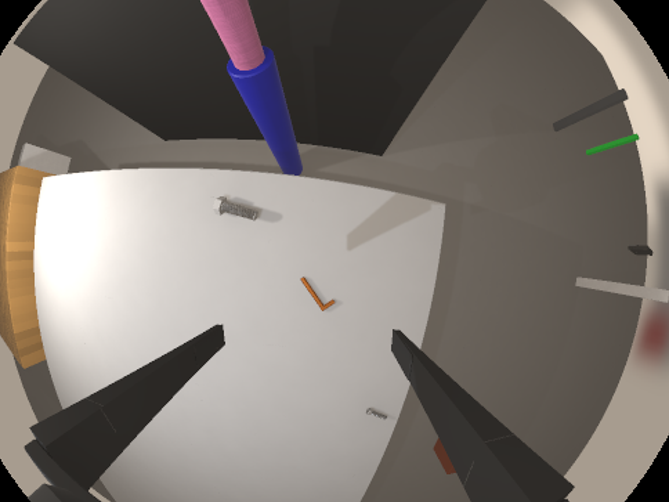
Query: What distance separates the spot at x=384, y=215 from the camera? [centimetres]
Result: 35.4 cm.
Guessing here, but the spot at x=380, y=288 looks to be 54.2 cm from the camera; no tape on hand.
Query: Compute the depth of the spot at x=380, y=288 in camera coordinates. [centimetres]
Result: 35.6 cm.
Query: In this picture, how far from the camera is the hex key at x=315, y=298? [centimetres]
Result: 34.6 cm.
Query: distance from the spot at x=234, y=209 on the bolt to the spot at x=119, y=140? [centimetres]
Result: 146.5 cm.
